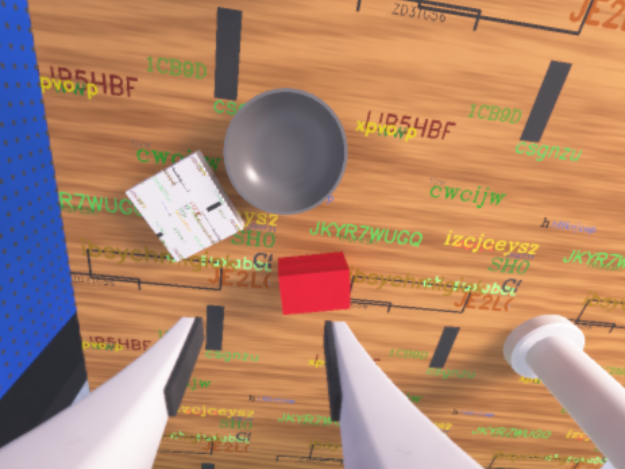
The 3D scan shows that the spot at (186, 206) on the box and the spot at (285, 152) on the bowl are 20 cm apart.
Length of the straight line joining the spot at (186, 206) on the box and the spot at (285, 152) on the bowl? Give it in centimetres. 20 cm
